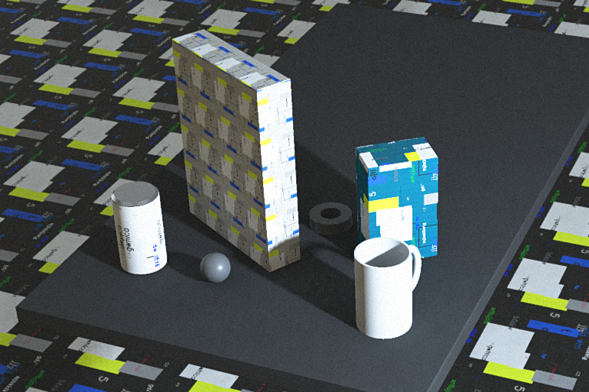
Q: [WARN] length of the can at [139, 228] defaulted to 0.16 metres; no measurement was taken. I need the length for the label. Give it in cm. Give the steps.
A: Depth ≈ 189.5 cm
Opposite edges: (133, 182), (145, 275)
Size in pixels = √((145 − 133)² + (275 − 182)²) = 94 px
Focal length ≈ 1340 px
Physical size = depth × size in pixels / focal length = 189.5 × 94 / 1340 = 13.3 cm
